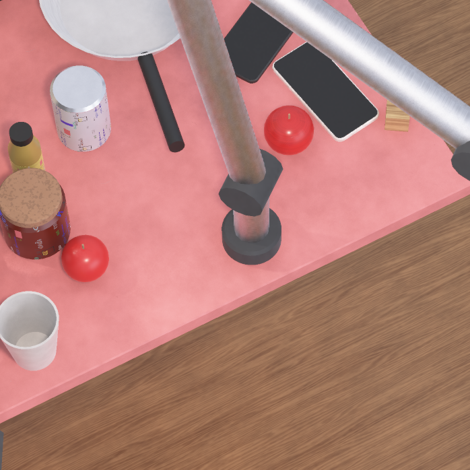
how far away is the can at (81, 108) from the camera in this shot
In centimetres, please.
257 centimeters.
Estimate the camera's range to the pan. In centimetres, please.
277 centimeters.
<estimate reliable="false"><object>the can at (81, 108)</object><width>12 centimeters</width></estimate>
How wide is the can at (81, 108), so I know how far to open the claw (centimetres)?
7 centimeters.
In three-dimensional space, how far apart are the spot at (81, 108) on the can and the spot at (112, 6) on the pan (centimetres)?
26 centimeters.
